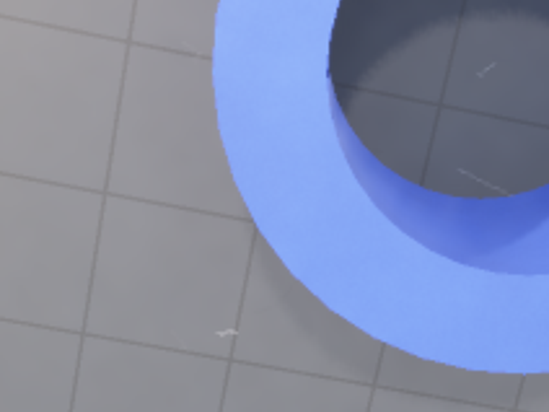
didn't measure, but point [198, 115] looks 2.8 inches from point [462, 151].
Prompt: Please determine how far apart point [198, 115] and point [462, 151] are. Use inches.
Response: 2.5

